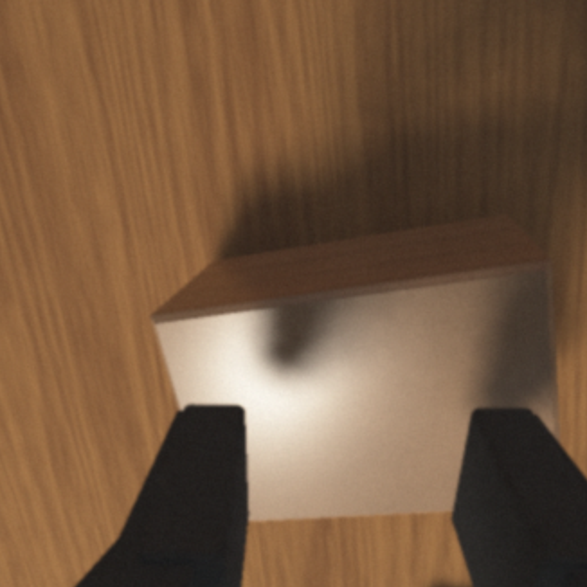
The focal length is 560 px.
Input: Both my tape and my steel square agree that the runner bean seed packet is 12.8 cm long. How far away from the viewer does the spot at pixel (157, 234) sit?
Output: 15.6 cm
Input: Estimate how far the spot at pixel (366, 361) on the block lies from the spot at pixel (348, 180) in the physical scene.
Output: 5.4 cm
